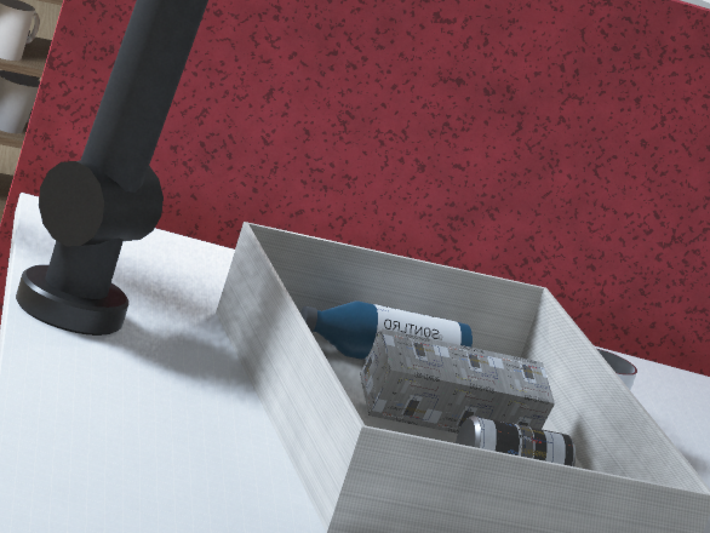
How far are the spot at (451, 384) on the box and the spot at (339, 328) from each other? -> Roughly 0.21 meters in a straight line.
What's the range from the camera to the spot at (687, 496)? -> Its depth is about 2.86 meters.
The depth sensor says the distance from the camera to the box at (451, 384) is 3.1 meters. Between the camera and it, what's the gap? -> 3.1 meters, going by the figure you gave.
